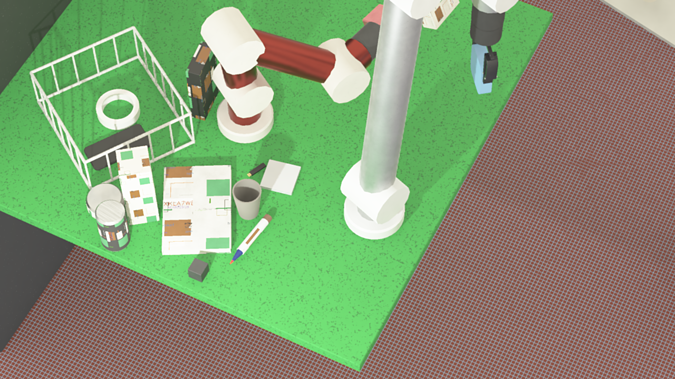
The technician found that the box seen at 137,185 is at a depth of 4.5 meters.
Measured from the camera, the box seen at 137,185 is 4.5 meters away.
